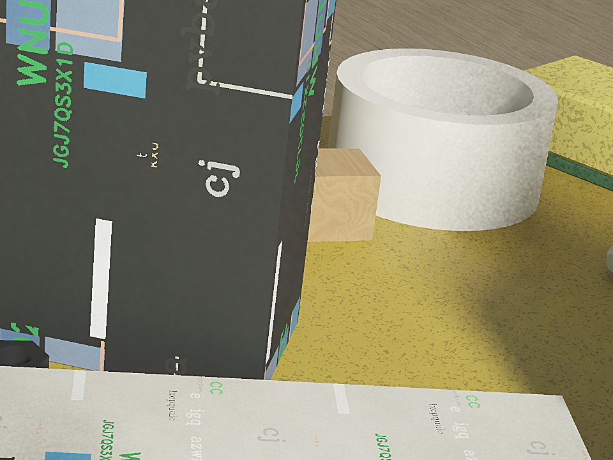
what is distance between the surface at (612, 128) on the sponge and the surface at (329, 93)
108.3 in
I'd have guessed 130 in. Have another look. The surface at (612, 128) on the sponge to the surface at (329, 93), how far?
108.3 in
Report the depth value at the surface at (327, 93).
133.5 in
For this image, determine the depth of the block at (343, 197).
22.7 in
